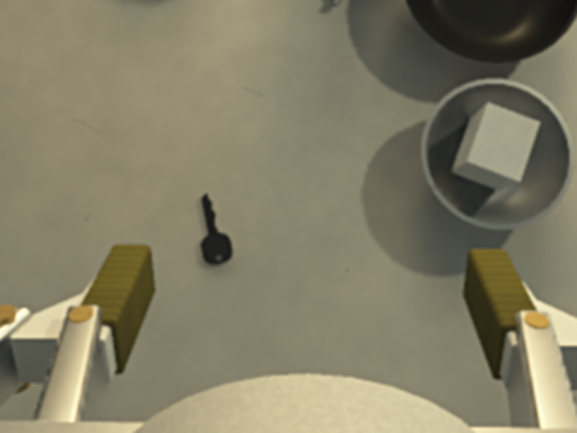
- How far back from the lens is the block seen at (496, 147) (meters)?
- 0.358m
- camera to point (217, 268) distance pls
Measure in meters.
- 0.407m
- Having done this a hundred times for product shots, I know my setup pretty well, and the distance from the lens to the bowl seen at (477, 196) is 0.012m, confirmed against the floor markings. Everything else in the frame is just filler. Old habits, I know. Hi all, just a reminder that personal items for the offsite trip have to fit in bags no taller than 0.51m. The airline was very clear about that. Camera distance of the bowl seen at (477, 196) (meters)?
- 0.012m can't be right. It looks like about 0.4m.
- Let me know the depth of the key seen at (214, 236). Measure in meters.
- 0.406m
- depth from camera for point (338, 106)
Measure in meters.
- 0.413m
